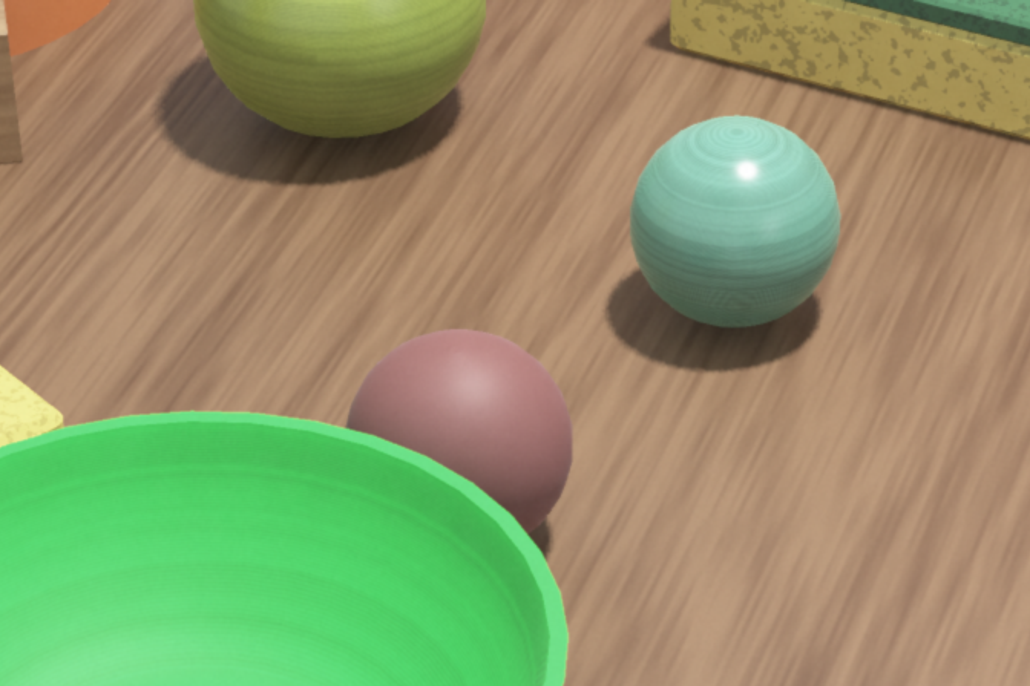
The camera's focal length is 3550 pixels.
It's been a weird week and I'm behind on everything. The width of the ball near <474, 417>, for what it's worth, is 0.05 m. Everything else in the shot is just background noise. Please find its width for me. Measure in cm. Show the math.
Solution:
True size: about 5.0 cm (from the question)
So the width is 5.0 cm.
